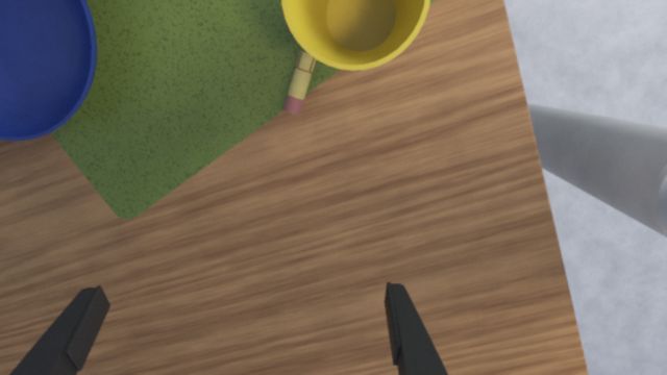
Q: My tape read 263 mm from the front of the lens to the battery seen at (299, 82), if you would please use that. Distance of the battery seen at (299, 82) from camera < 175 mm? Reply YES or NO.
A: NO
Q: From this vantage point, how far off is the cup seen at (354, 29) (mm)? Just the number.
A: 260
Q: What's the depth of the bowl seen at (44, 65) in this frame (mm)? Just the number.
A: 284
